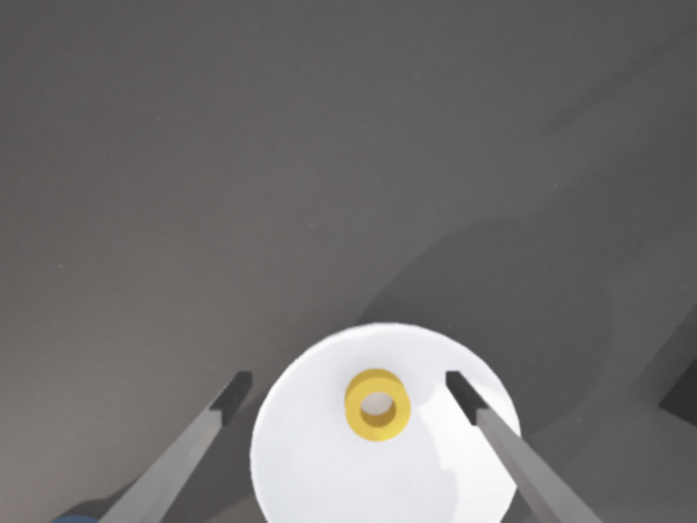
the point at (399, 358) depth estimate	26.9 cm
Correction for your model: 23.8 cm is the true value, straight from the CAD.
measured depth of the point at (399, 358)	23.8 cm
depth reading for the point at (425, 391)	24.2 cm
